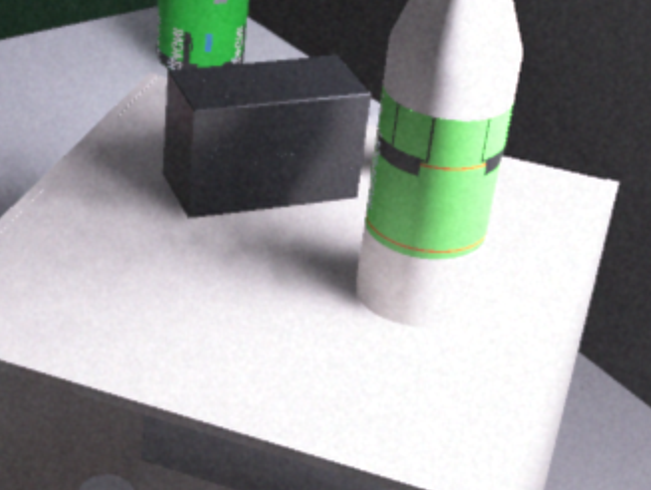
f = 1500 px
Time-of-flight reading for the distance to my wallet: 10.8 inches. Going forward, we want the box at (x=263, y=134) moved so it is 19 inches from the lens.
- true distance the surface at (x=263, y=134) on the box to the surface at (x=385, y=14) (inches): 25.3
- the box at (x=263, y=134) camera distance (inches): 31
